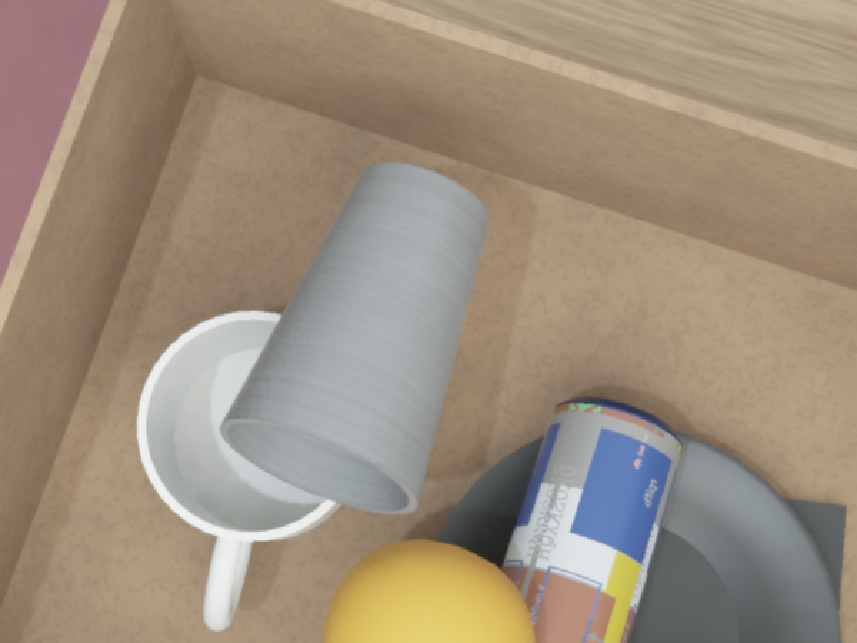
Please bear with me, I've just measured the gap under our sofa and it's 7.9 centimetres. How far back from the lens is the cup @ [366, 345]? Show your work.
Physical span ≈ 12.5 cm
Edge pixels: (306, 490), (458, 185)
Apparent span = √((458 - 306)² + (490 - 185)²) = 341 px
Focal length ≈ 1620 px
Depth = focal length · physical span / apparent span = 1620 · 12.5 / 341 = 59.4 cm
